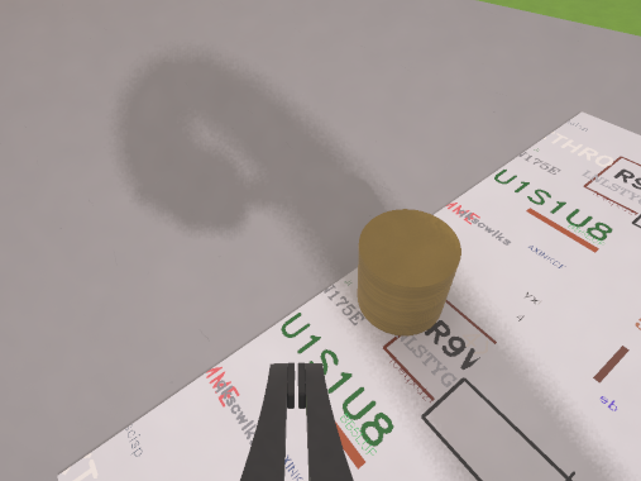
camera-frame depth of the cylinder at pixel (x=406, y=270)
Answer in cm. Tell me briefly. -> Somewhere near 18 cm.
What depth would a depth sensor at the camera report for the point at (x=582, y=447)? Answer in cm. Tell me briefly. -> Close to 17.5 cm.
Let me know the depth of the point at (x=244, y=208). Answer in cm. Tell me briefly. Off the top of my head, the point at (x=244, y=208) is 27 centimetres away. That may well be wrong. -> Its depth is about 28 cm.
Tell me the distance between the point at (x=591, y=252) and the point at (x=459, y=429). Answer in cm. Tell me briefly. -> That's roughly 13.7 cm.
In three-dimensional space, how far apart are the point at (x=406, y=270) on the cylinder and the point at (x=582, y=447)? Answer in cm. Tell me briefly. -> About 10.5 cm, straight-line.
